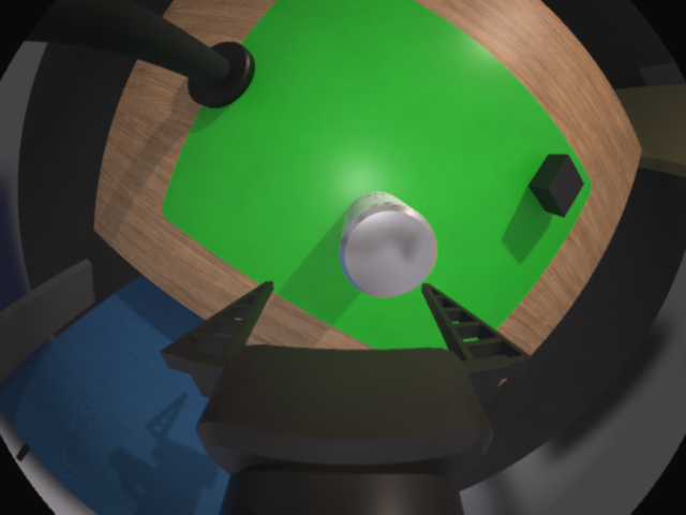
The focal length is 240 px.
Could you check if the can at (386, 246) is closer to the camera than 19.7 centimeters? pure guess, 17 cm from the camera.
yep
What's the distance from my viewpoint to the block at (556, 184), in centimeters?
Roughly 19.8 centimeters.
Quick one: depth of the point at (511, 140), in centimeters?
I'd estimate 22.4 centimeters.
